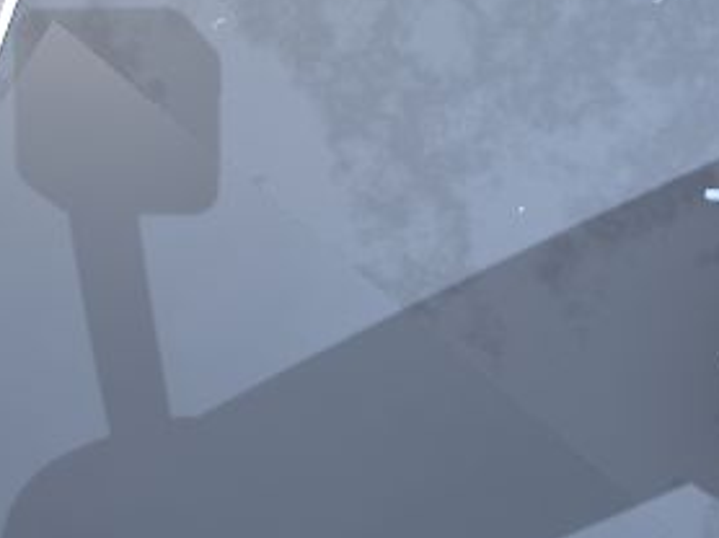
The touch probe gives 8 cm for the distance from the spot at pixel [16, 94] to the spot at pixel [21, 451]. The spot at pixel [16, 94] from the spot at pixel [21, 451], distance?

8 cm

